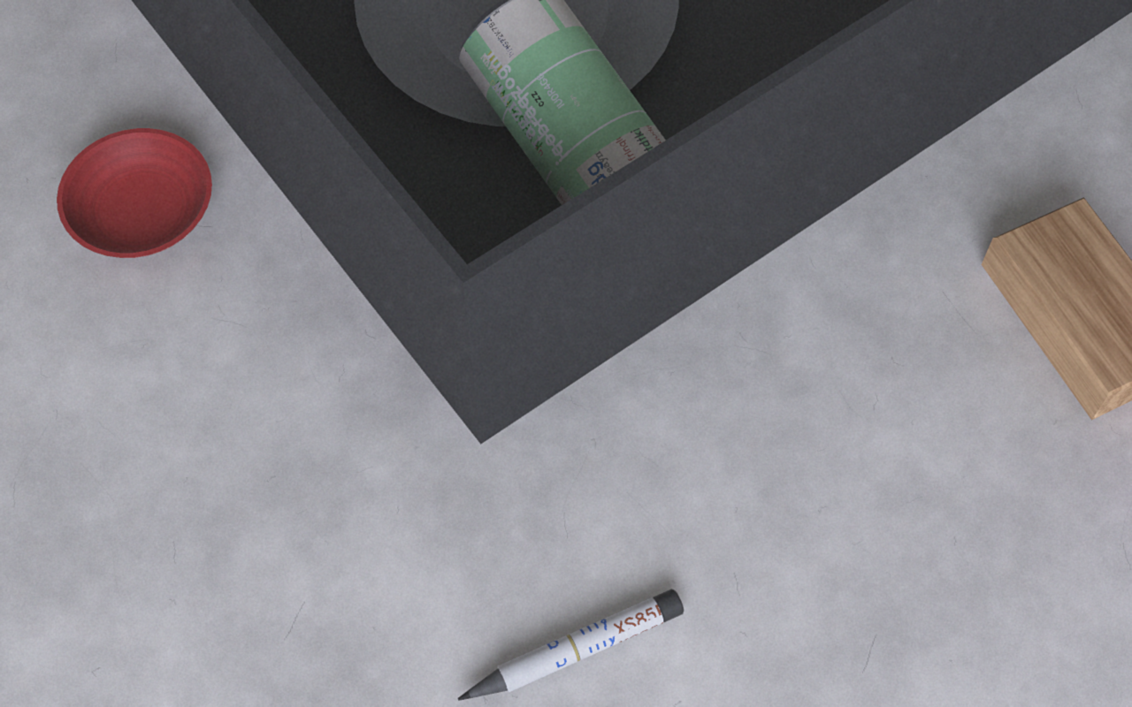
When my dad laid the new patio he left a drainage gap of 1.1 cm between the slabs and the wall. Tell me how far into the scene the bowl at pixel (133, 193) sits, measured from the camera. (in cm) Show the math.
Real size: about 8.5 cm
Endpoints: (57, 193), (210, 193)
Size in pixels = 210 - 57 = 153 px
Focal length: about 1650 px
Depth = focal length * real size / size in pixels = 1650 * 8.5 / 153 = 91.7 cm
